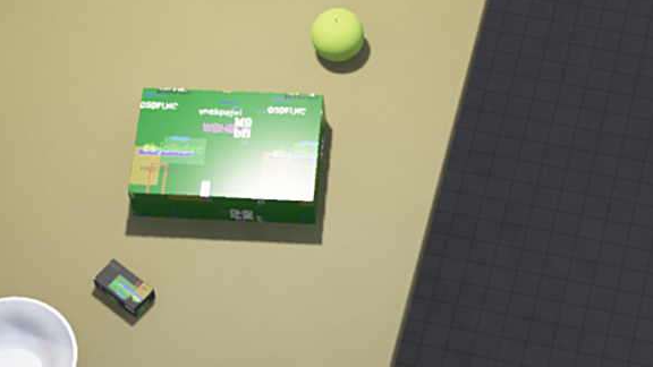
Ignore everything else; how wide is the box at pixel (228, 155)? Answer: I'd say 0.17 metres.
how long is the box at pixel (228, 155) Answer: Around 0.24 metres long.
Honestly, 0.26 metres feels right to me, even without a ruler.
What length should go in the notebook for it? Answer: My estimate is 0.24 metres.
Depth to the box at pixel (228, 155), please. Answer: Estimated at 3.15 metres.
